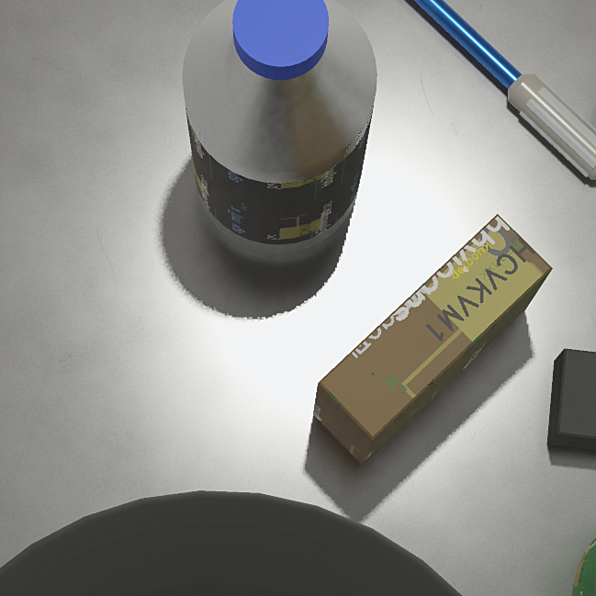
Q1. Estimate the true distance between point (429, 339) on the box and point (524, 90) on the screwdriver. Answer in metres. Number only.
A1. 0.134

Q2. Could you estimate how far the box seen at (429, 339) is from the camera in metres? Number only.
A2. 0.662

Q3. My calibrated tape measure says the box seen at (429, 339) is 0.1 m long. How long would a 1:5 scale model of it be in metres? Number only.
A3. 0.02

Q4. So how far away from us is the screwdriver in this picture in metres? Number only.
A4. 0.717

